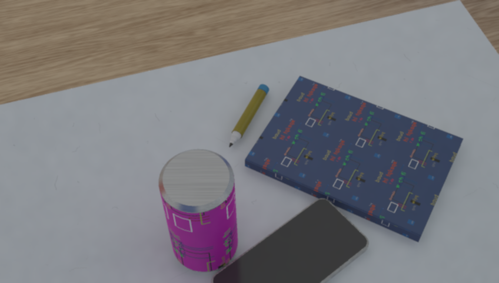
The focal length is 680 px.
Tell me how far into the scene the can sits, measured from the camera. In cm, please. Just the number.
56.9
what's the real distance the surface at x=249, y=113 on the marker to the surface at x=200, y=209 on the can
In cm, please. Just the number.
22.1
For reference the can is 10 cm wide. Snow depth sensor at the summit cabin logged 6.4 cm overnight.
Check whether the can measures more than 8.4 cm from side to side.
yes
